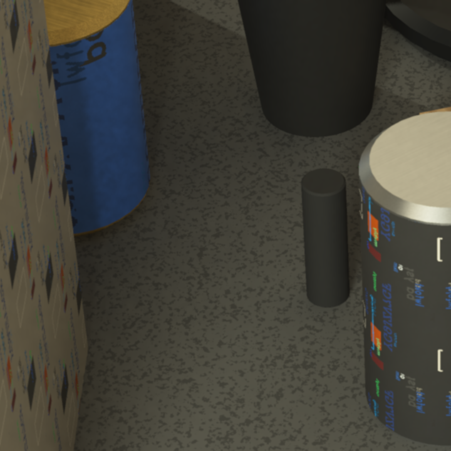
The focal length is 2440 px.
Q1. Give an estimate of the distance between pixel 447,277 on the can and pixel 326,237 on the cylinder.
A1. 11.3cm

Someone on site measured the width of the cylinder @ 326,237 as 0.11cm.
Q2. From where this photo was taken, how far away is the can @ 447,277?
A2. 90.1cm

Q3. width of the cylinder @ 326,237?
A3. About 1.8cm, going by the photo. Is 0.11cm a typo?

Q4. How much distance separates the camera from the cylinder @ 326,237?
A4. 100.5cm

